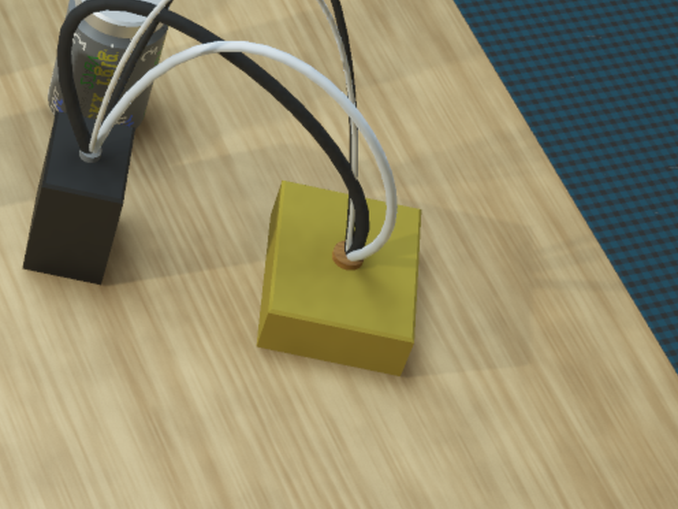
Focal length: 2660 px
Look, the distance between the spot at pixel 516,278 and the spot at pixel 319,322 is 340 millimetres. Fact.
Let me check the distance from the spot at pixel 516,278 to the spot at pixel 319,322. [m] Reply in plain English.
Taking depth into account, the spot at pixel 516,278 and the spot at pixel 319,322 are 0.34 meters apart.

